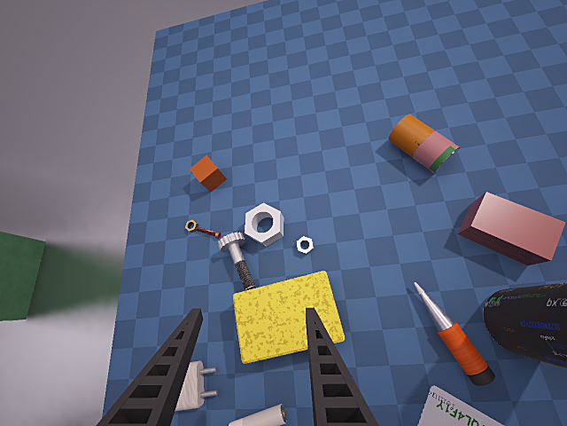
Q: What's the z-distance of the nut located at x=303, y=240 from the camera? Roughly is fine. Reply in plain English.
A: Approximately 27 cm.
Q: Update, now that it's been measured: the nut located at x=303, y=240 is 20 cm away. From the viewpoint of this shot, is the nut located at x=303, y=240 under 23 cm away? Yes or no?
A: Yes.
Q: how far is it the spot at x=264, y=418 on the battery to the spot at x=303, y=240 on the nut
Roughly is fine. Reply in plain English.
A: Straight line: 12 cm.
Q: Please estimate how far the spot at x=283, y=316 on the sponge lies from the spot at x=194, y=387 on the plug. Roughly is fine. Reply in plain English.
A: Straight line: 8 cm.
